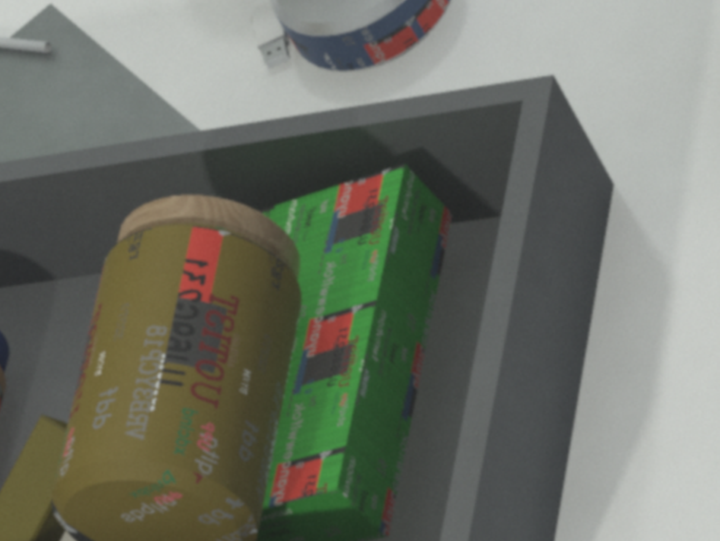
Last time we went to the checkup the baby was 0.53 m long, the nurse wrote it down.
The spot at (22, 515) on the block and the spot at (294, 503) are 0.13 m apart.
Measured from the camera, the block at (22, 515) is 1.69 m away.
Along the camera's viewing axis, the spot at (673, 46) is 1.79 m out.
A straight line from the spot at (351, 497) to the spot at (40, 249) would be 0.28 m long.
